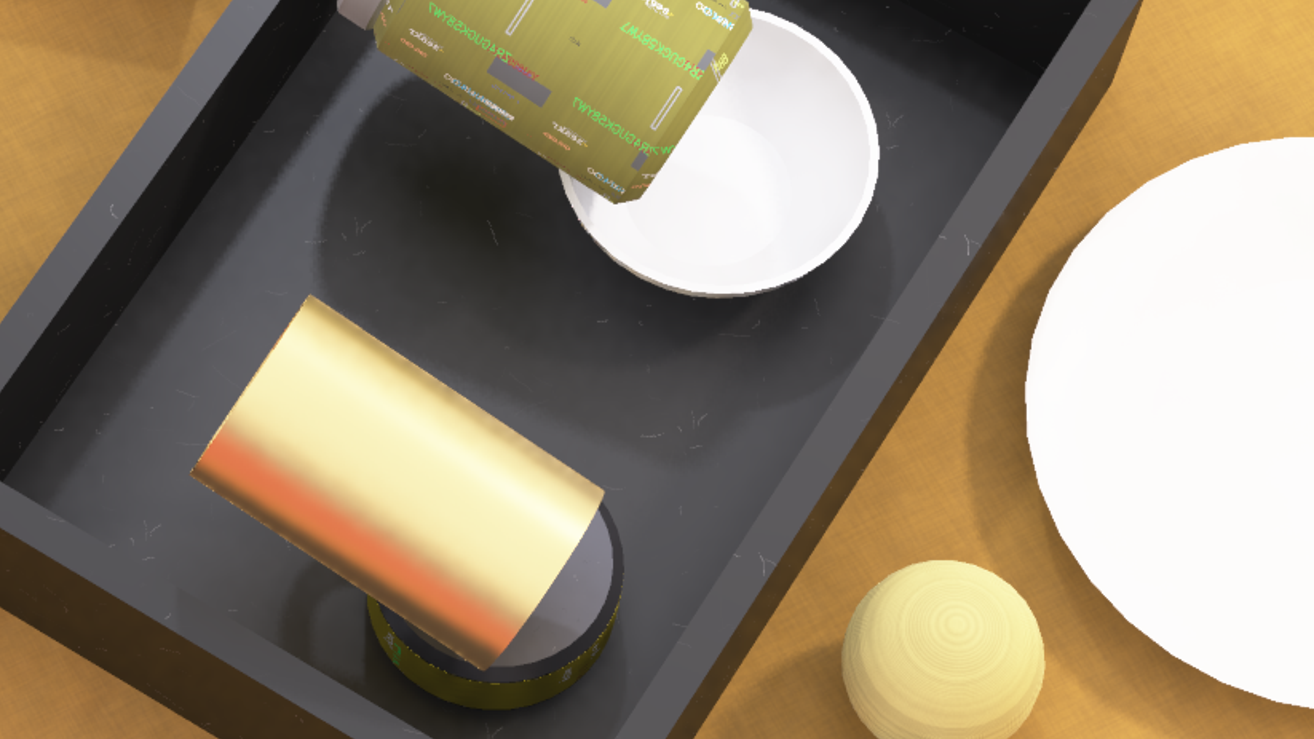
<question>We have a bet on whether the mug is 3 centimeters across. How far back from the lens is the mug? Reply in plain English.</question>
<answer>Estimated at 160 centimeters.</answer>
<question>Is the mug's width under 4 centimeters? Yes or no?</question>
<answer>No</answer>
